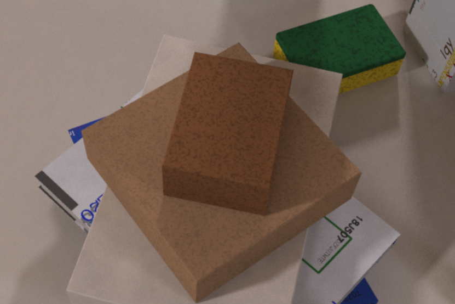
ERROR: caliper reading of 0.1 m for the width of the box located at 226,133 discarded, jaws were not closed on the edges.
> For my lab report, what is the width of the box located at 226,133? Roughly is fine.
0.06 m
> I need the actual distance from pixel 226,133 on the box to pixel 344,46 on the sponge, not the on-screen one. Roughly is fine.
0.21 m
